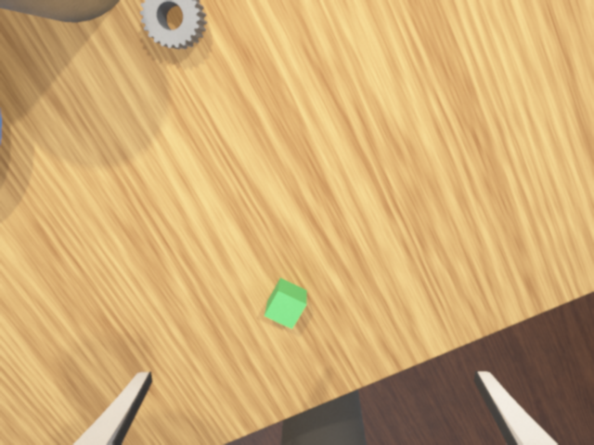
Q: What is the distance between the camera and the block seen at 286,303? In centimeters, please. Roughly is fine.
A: 27 cm.
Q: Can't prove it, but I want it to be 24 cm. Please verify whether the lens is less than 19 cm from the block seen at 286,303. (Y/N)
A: N.
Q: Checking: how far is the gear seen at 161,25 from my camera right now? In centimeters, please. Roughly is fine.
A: 23 cm.
